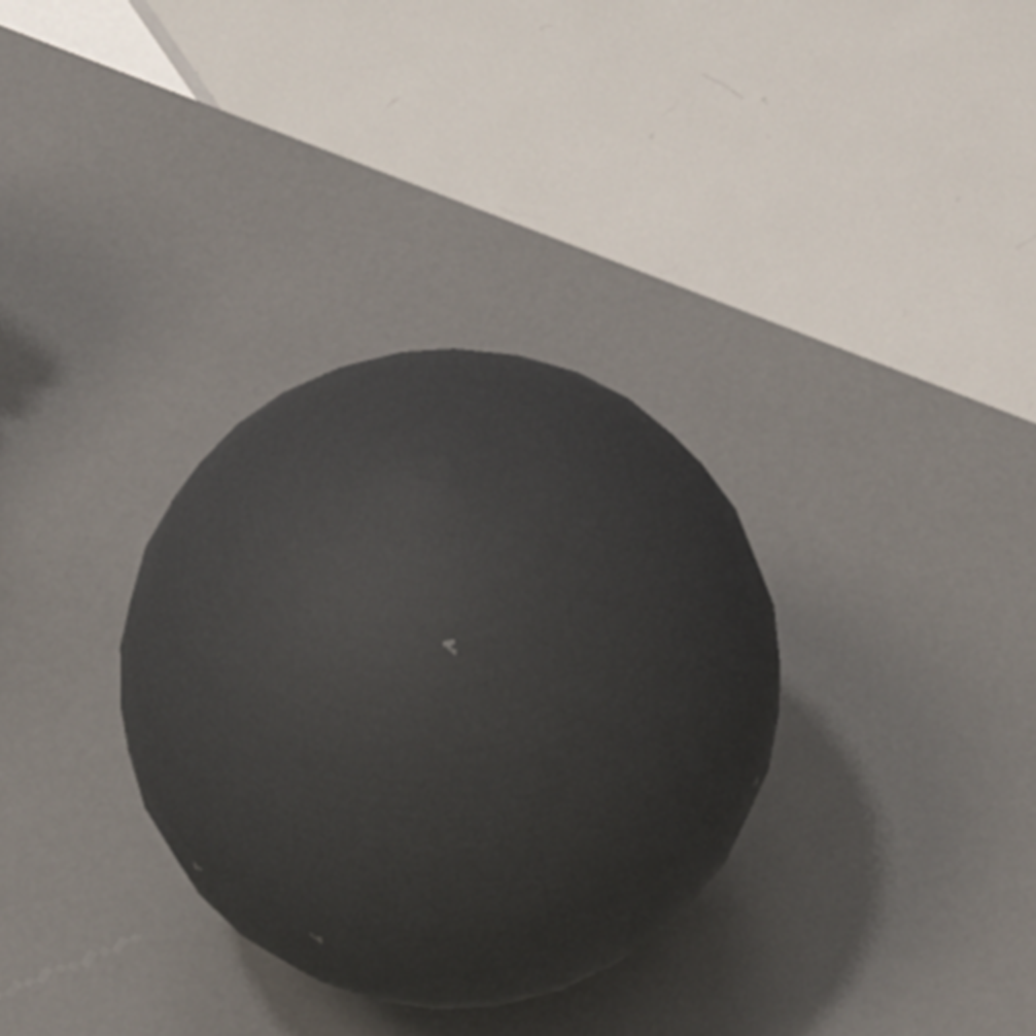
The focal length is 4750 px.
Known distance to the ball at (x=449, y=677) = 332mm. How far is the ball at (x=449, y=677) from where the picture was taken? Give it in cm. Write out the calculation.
Depth = 33.2 cm (given)
There's nothing to calculate: the depth is 33.2 cm.
